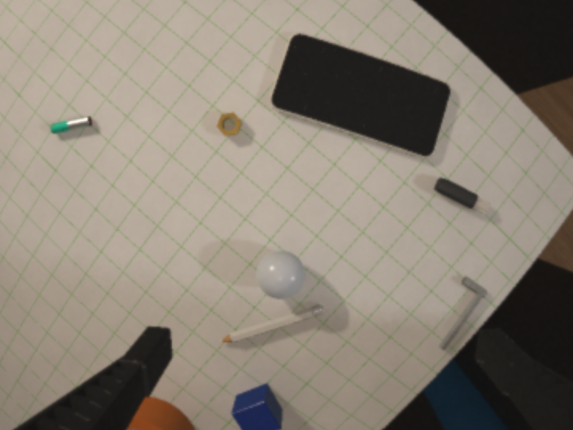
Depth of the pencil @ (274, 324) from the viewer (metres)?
0.41 m.
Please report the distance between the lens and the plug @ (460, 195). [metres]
0.38 m.
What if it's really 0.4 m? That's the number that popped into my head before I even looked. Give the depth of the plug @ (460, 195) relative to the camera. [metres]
0.38 m.
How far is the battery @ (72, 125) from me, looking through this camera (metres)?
0.39 m.
